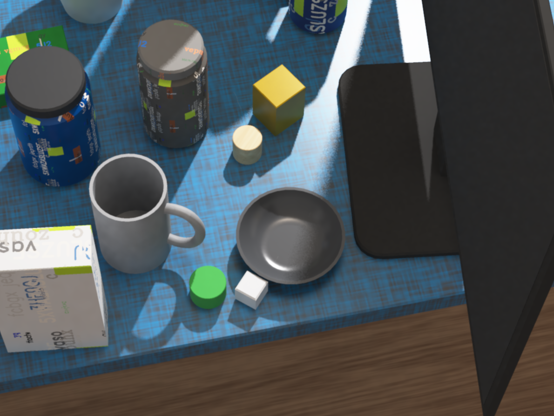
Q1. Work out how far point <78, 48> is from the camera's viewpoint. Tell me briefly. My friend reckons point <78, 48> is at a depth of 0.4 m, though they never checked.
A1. Point <78, 48> sits about 1.48 m away.

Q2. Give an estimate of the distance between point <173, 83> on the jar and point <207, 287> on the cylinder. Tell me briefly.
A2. About 0.19 m apart.

